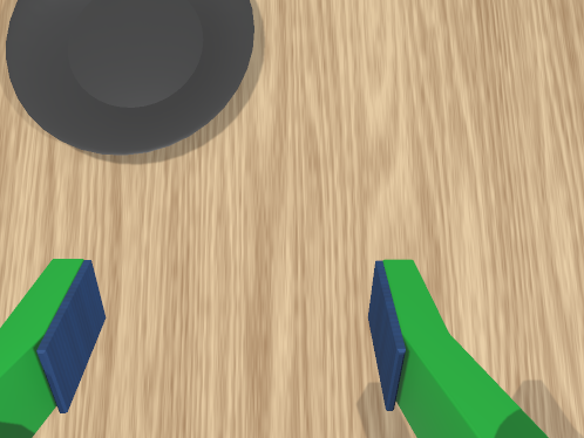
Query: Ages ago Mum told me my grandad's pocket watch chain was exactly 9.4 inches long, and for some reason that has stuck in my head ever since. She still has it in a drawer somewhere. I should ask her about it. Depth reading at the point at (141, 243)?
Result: roughly 12.3 inches
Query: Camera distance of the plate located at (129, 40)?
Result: roughly 13 inches
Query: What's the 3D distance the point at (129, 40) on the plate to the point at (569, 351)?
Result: roughly 13.1 inches
